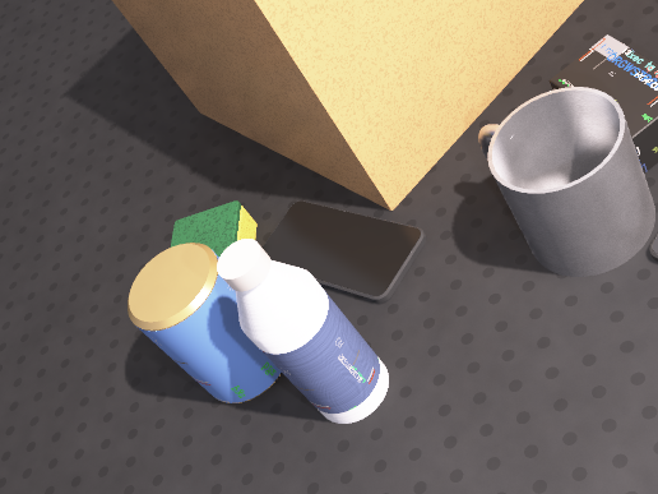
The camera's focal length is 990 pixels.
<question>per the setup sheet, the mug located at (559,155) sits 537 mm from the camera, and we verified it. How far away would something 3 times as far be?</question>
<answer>1611 mm</answer>
